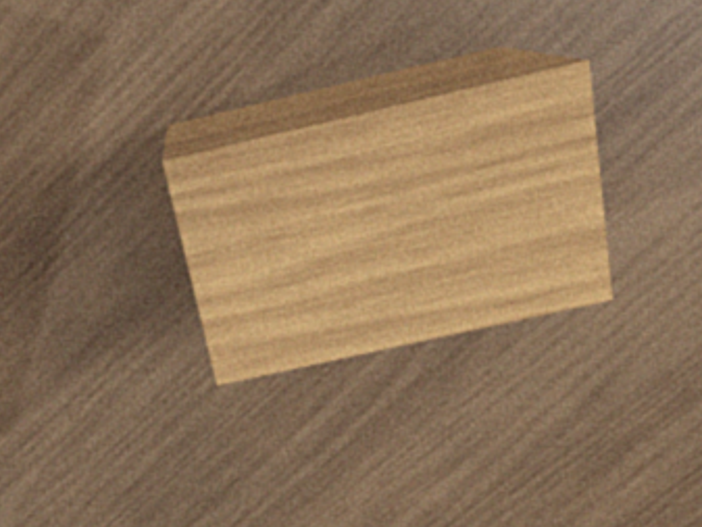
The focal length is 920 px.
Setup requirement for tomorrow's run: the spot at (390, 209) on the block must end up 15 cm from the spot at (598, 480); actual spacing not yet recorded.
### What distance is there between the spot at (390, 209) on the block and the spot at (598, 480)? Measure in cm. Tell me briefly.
Around 14.5 cm, point to point.

